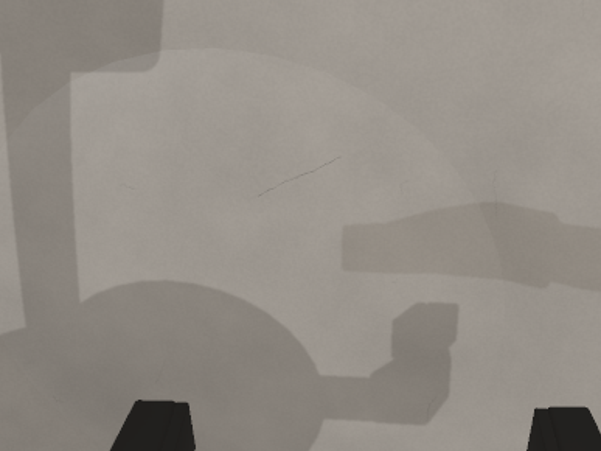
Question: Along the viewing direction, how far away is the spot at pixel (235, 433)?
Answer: 0.241m or so.

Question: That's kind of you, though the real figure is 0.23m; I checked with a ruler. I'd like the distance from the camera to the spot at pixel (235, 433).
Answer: According to the information above, 0.23m.

